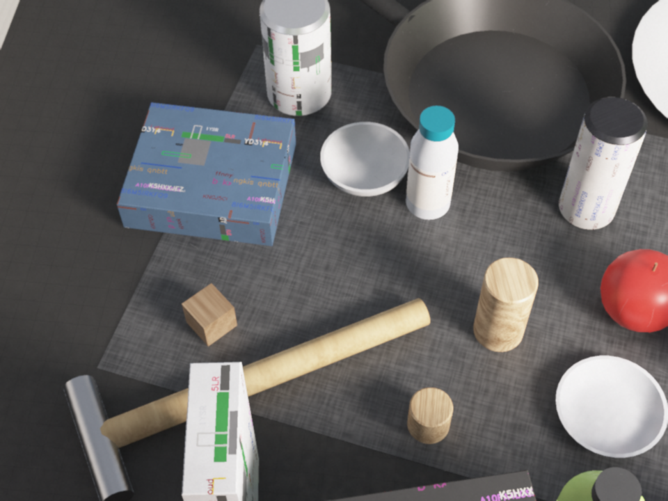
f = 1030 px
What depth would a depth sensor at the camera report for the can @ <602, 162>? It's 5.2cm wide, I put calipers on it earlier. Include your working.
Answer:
Real size = 5.2 cm (as stated)
Opposite edges: (572, 153), (630, 173)
Apparent size = √((630 - 572)² + (173 - 153)²) = 61 px
Depth = focal length × real size / apparent size = 1030 × 5.2 / 61 = 87.8 cm
